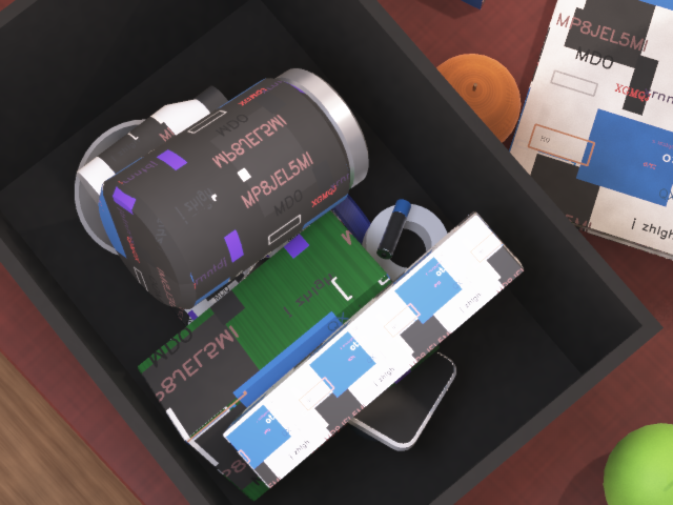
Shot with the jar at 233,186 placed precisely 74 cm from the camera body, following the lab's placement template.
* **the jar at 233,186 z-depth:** 74 cm
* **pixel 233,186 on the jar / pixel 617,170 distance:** 32.9 cm
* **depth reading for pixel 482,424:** 94.1 cm
